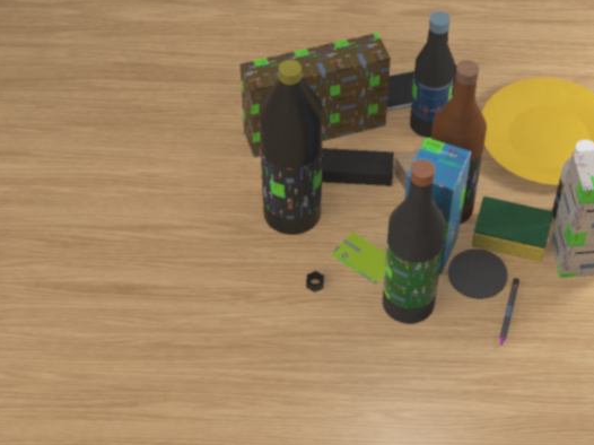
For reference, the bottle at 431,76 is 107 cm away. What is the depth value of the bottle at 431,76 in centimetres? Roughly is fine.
The depth is 107 cm.
